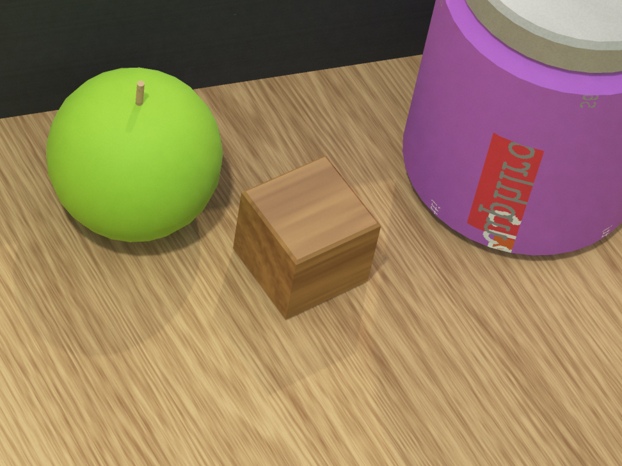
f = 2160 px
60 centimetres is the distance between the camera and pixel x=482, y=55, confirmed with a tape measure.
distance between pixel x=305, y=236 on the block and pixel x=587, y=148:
8 centimetres.
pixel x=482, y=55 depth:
60 centimetres.
